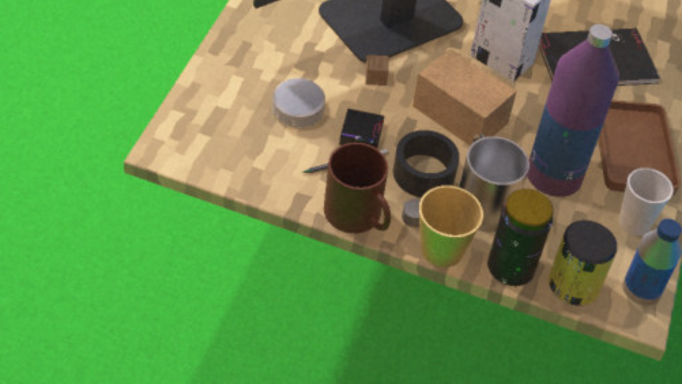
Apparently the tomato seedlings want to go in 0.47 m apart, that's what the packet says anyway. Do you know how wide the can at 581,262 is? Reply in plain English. In reality, the can at 581,262 is 0.07 m wide.
